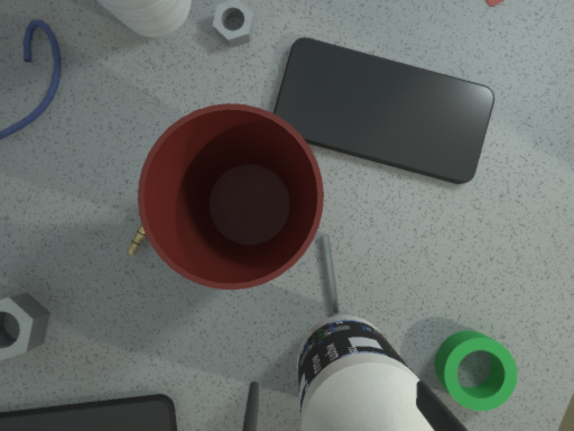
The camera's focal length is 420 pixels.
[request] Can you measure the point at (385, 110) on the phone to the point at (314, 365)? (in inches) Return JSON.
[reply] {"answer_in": 6.9}
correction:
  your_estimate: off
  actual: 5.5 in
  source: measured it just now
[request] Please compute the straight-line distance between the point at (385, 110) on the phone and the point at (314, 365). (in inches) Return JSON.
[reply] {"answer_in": 5.5}
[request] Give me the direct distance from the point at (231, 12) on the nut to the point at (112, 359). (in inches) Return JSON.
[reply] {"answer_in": 8.1}
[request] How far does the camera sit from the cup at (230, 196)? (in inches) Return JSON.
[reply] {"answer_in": 9.2}
